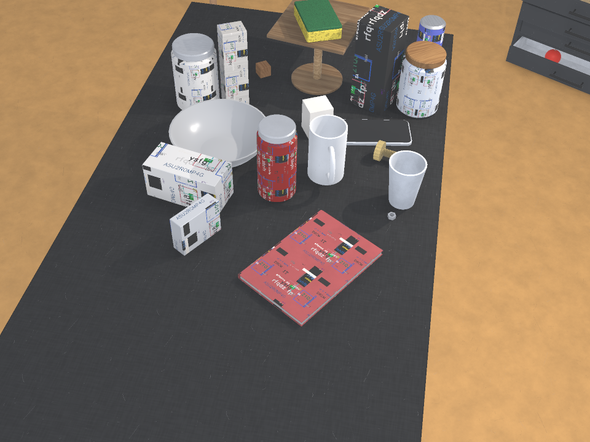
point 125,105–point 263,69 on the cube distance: 51 inches.
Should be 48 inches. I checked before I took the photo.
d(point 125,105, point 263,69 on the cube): 48 inches.
